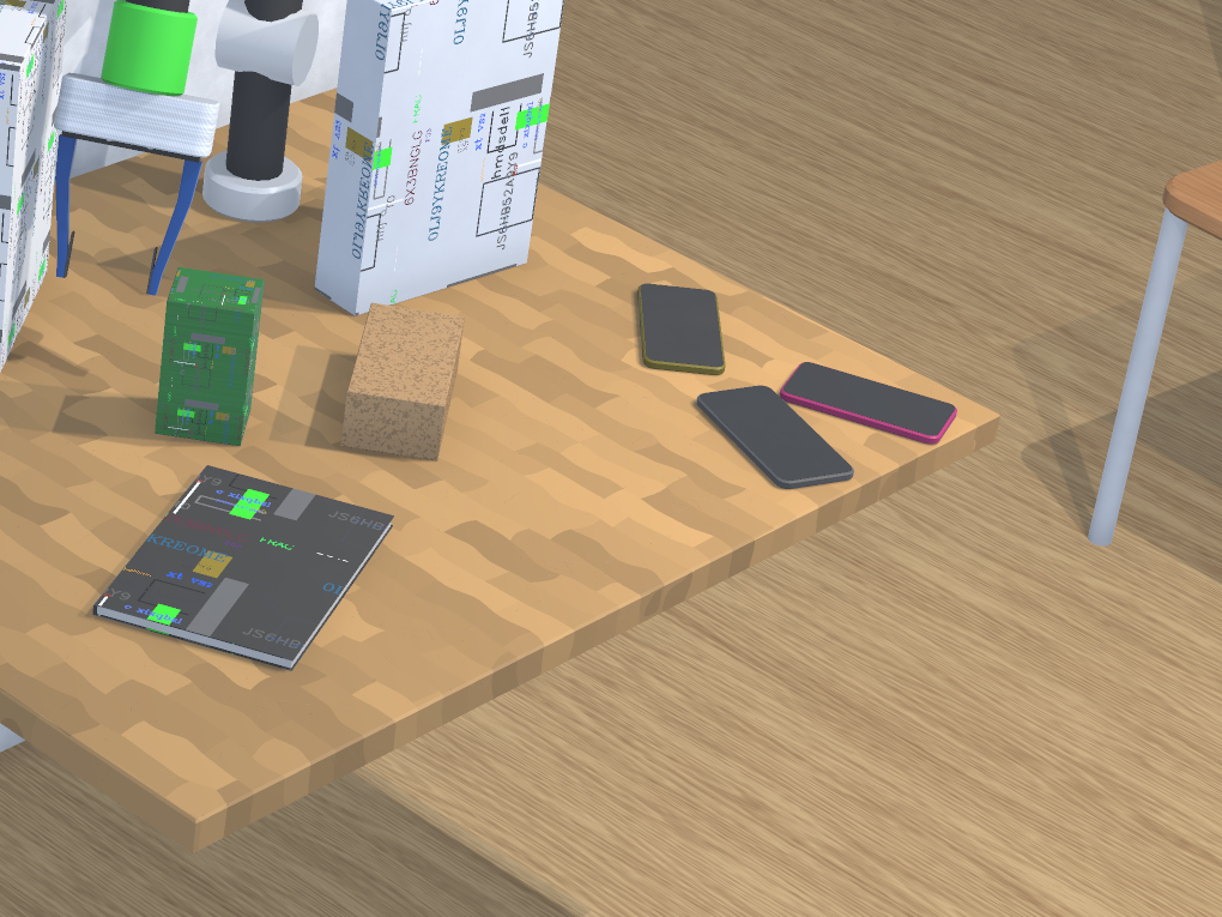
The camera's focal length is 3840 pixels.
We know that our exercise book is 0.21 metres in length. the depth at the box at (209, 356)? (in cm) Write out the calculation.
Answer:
Actual size ≈ 13.8 cm
Opposite edges: (199, 439), (217, 272)
Size in pixels = √((217 - 199)² + (439 - 272)²) = 168 px
Distance from the camera = focal length · actual size / size in pixels = 3840 · 13.8 / 168 = 315.4 cm
